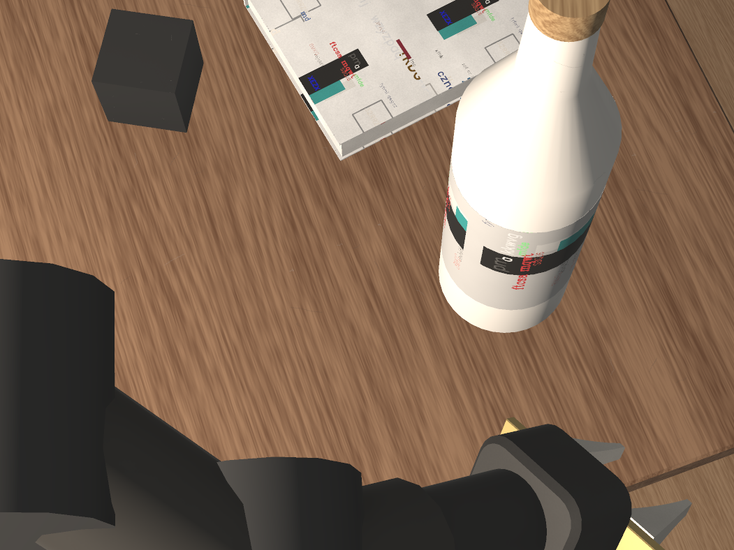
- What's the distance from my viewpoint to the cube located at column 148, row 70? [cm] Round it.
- 76cm
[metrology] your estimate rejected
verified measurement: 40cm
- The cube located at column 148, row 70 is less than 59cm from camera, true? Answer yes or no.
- Yes
